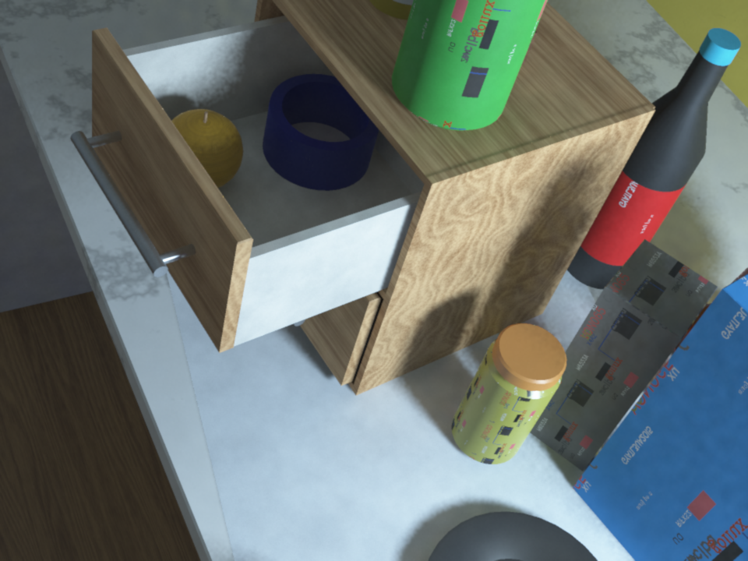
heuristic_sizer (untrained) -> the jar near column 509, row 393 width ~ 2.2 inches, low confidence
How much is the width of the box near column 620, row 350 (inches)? 2.7 inches
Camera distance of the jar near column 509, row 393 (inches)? 32.3 inches
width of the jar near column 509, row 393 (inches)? 2.5 inches
